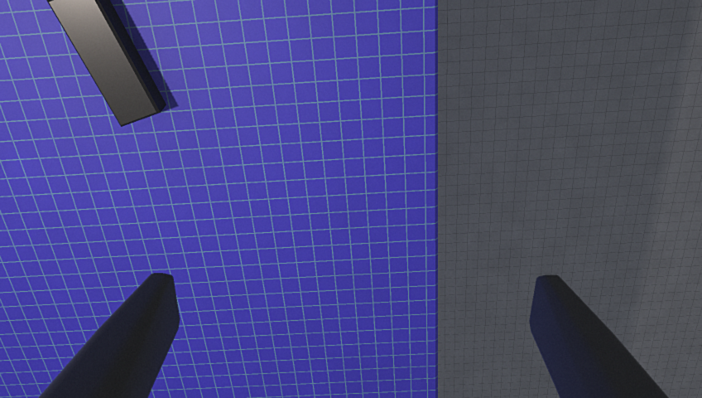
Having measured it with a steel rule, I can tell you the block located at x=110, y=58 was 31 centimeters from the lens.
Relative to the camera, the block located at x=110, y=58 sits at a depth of 31 centimeters.
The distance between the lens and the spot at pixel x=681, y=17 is 108.4 centimeters.
